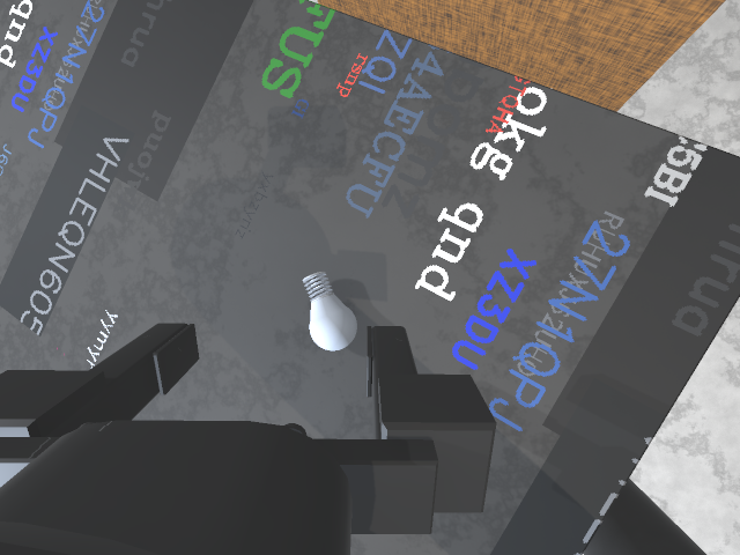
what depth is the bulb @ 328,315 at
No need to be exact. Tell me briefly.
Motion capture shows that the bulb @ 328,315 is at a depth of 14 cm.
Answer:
You said it's 14 cm.
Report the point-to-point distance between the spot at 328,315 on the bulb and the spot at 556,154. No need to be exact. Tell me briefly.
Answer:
12 cm
